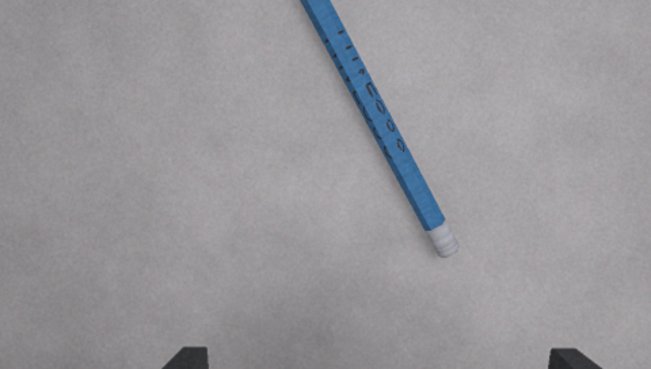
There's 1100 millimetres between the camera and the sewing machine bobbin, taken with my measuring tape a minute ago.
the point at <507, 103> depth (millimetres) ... 210
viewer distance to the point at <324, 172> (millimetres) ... 221
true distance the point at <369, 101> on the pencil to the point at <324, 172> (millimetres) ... 38
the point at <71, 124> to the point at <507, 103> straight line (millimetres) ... 190
